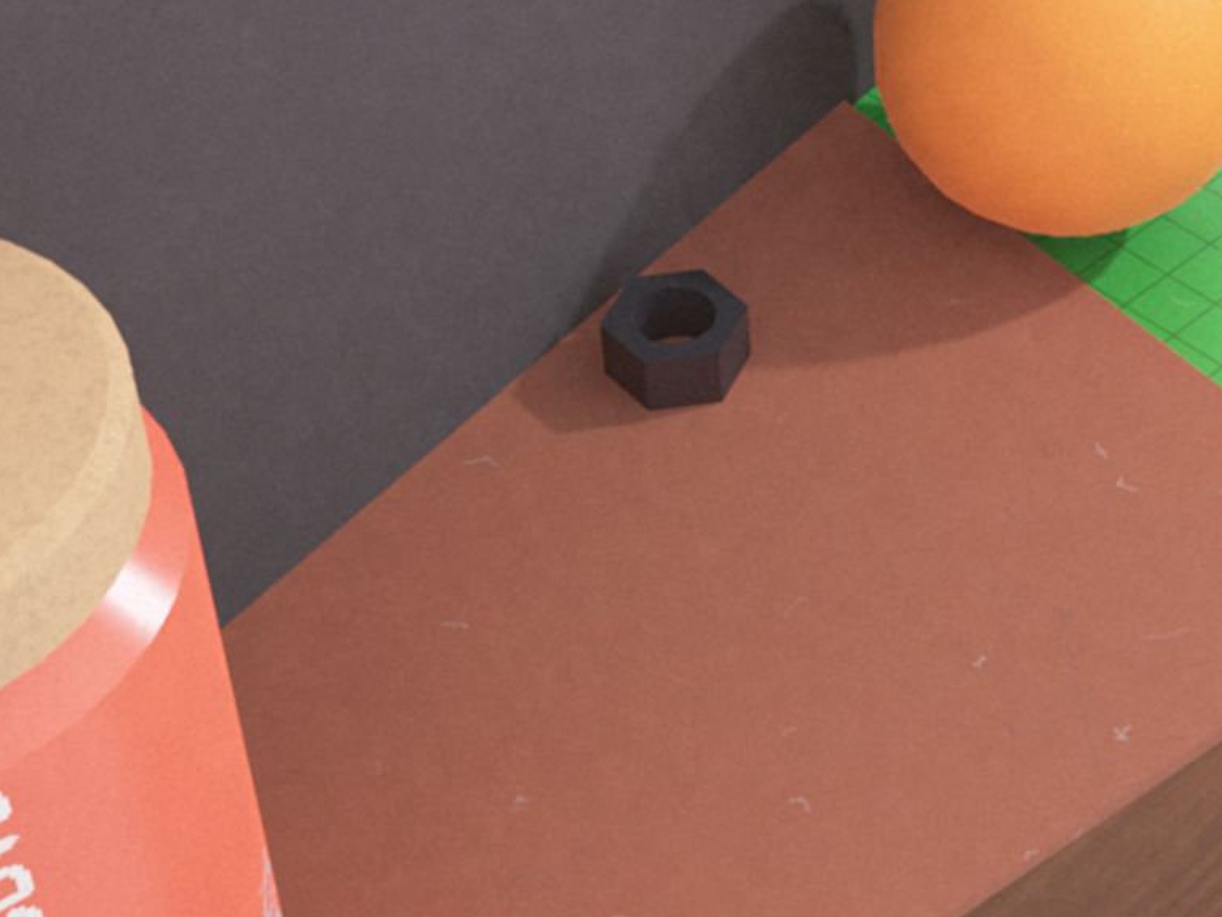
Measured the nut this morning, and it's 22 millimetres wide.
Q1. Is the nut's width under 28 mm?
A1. Yes

